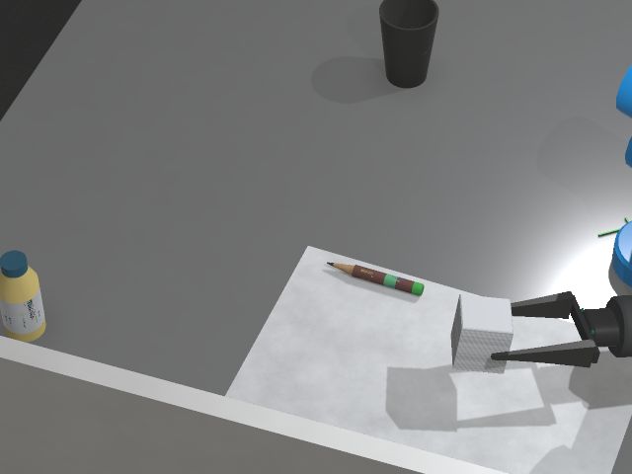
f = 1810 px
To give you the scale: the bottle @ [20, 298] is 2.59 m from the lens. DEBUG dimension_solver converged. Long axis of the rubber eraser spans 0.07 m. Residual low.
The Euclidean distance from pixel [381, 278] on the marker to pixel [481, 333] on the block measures 0.41 m.
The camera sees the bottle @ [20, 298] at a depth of 2.59 m.
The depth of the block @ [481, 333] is 2.33 m.
